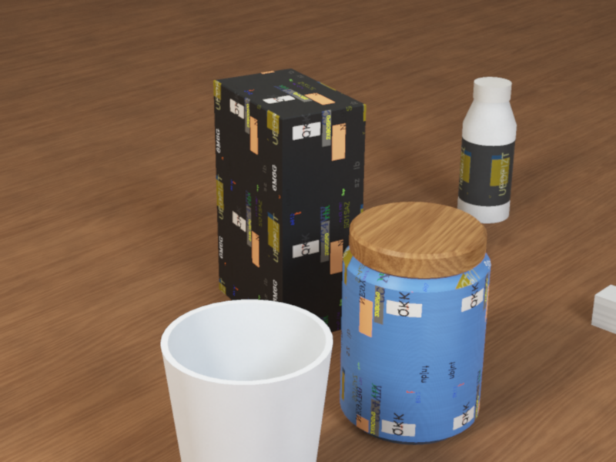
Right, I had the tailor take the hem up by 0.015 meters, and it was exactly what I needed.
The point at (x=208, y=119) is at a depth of 1.179 meters.
